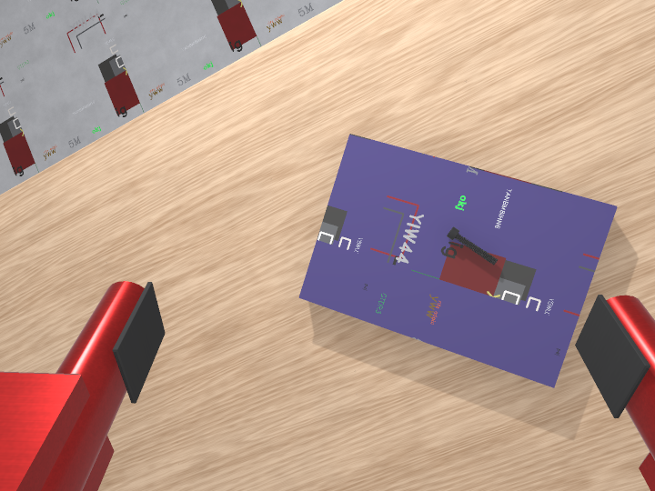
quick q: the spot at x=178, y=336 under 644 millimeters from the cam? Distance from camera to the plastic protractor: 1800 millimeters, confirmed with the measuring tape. Yes.
